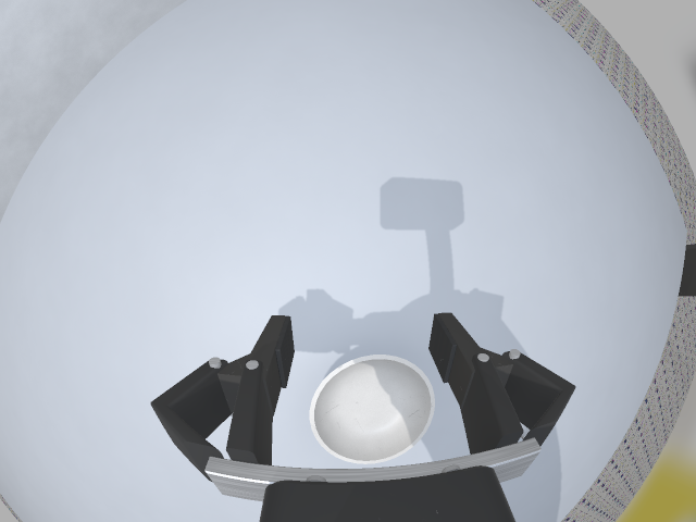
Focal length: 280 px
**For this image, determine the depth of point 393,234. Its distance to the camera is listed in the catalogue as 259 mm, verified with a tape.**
259 mm

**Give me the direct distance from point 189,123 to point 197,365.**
~251 mm

